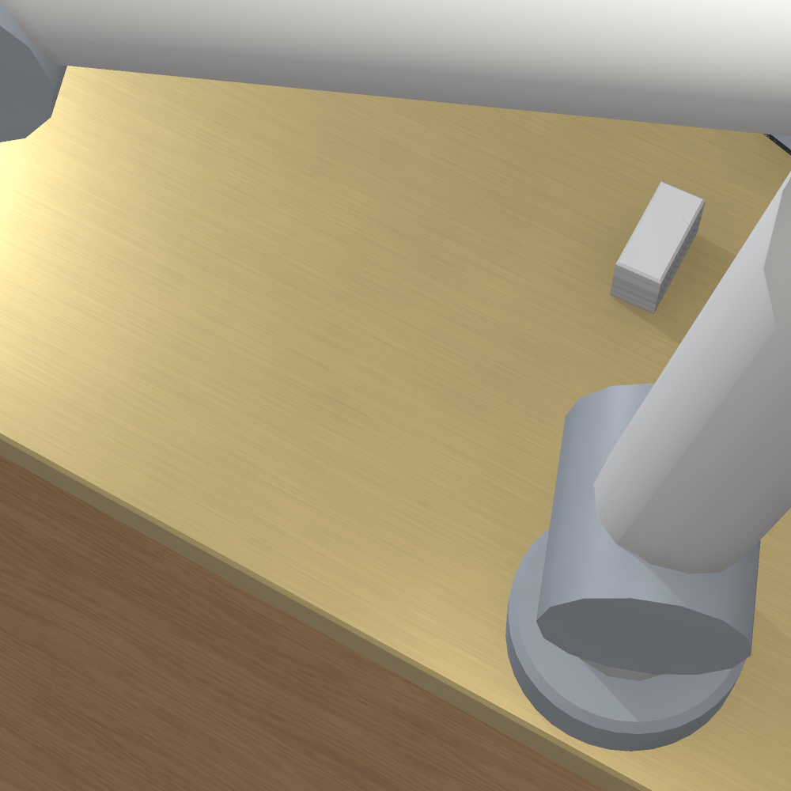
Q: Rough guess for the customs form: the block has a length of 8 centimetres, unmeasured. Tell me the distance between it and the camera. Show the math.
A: Real size ~ 6.1 cm
Edge pixels: (627, 302), (686, 192)
Apparent size = sqrt((686 - 627)**2 + (302 - 192)**2) = 125 px
Focal length ~ 1750 px
Distance from the camera = focal length * real size / apparent size = 1750 * 6.1 / 125 = 85.4 cm
